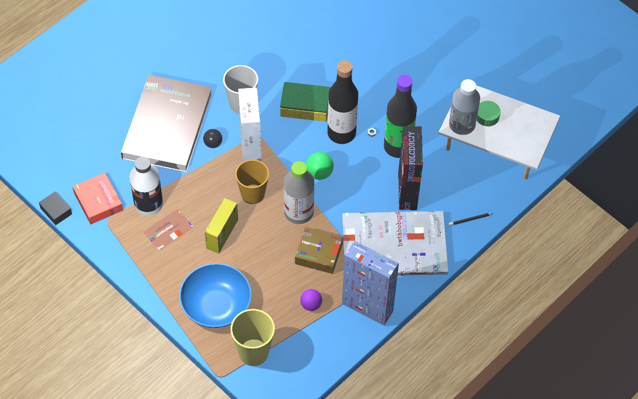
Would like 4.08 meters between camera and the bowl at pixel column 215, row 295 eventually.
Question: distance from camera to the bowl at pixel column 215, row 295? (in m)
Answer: Approx. 3.11 meters

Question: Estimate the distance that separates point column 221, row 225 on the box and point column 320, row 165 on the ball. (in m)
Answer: Approx. 0.25 meters

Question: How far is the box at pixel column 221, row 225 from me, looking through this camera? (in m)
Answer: Approx. 3.11 meters

